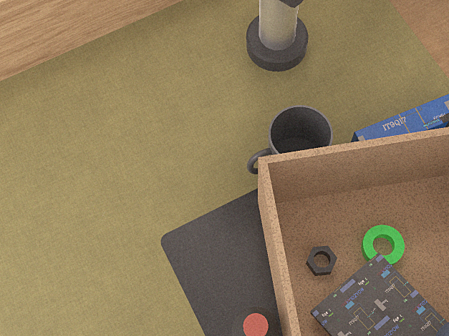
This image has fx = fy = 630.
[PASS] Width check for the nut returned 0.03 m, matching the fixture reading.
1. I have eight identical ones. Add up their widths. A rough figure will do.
0.24 m
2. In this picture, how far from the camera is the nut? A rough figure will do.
0.73 m
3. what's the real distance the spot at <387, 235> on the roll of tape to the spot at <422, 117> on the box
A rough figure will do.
0.16 m
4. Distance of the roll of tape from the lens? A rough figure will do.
0.74 m
